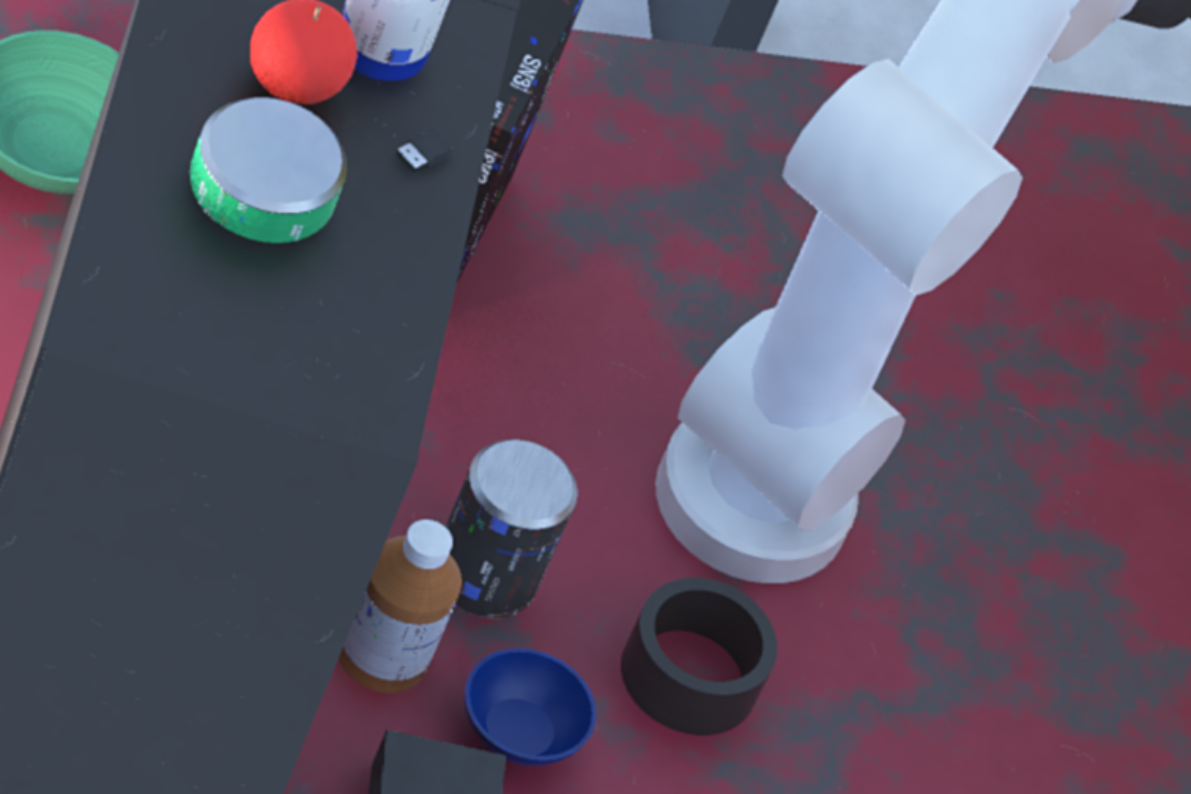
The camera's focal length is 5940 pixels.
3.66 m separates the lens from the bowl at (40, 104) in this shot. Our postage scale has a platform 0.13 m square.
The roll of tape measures 0.08 m across.
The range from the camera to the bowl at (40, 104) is 3.66 m.
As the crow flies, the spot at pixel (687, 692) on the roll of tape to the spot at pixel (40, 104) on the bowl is 0.56 m.
